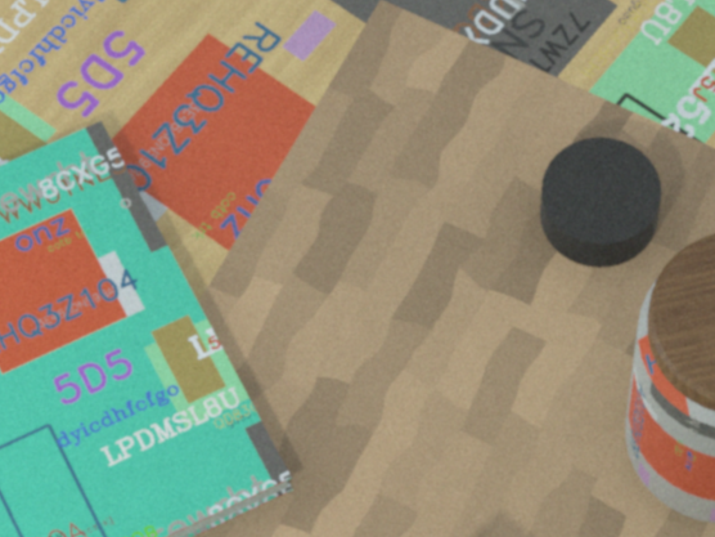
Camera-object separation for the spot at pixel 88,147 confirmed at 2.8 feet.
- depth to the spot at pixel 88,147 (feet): 2.8
